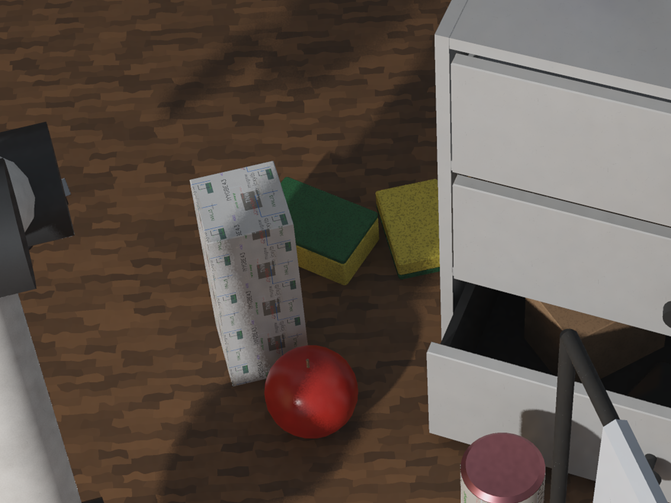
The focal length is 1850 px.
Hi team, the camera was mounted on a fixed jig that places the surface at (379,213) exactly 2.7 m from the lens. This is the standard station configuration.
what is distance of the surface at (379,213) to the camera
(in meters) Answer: 2.7
